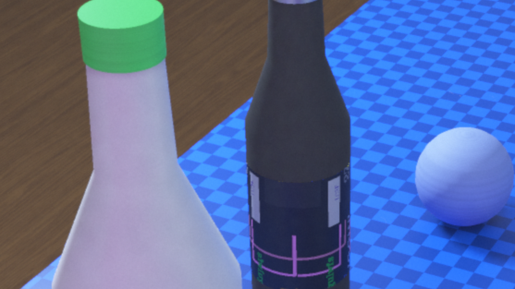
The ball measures 6.5 cm across.
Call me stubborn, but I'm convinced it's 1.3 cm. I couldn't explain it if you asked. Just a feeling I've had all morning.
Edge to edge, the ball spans 6.5 cm.
